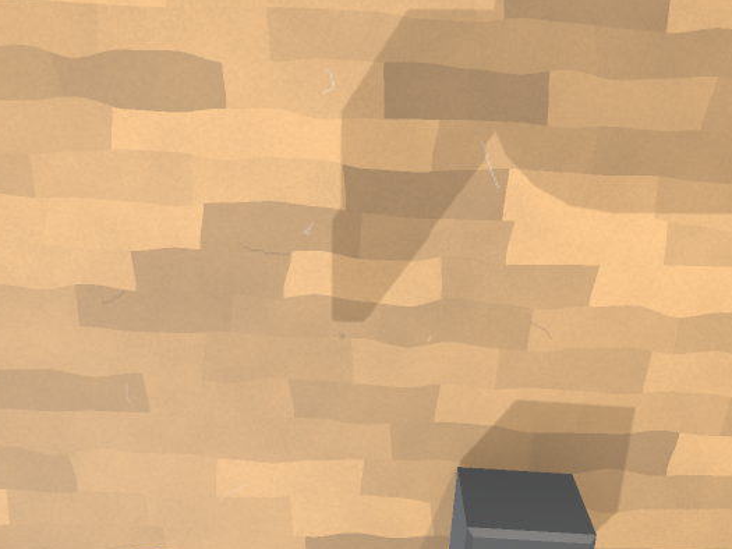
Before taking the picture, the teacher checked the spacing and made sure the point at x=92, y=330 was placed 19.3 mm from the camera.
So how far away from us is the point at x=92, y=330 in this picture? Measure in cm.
That 19.3 mm doesn't fit this picture. I'd estimate 19.3 cm.
